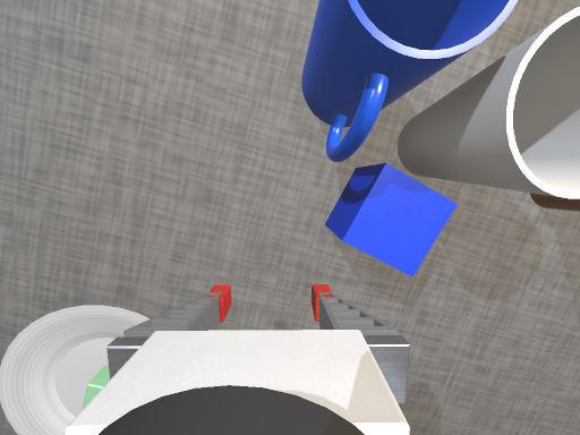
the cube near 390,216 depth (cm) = 15
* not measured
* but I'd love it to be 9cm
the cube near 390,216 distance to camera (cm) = 15
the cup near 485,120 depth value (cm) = 11
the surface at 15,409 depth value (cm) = 21
